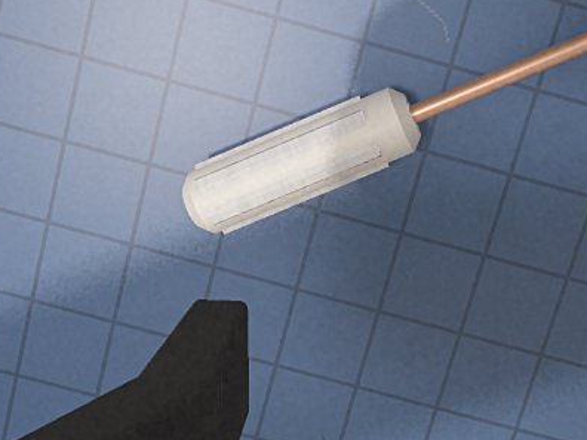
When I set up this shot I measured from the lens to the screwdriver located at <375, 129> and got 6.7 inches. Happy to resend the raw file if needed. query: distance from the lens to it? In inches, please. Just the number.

6.7

